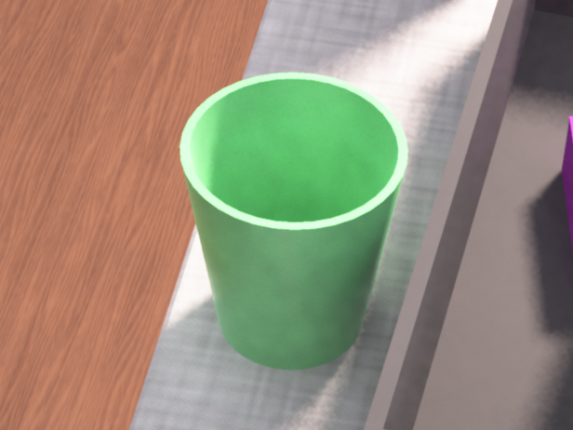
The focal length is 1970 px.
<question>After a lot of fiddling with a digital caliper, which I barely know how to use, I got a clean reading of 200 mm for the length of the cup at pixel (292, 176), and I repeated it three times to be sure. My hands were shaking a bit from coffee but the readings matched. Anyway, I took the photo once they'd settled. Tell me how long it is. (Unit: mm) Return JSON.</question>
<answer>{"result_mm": 200}</answer>
